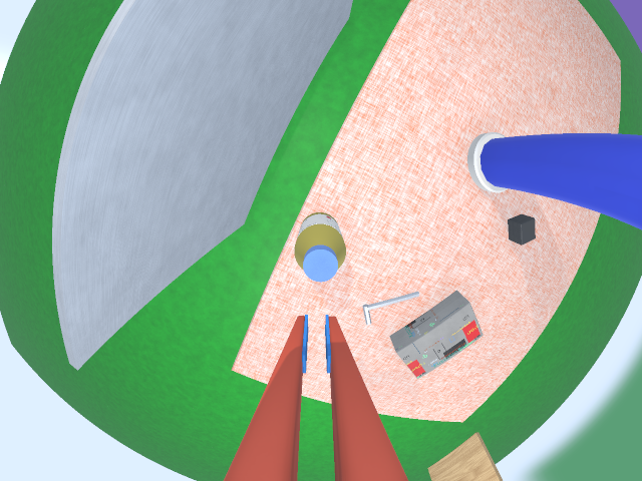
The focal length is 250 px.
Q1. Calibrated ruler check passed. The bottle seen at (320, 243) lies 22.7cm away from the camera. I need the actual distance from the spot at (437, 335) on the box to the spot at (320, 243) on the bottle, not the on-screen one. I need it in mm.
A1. 250

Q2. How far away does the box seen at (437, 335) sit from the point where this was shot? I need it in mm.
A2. 333

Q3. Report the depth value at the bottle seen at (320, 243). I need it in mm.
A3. 227

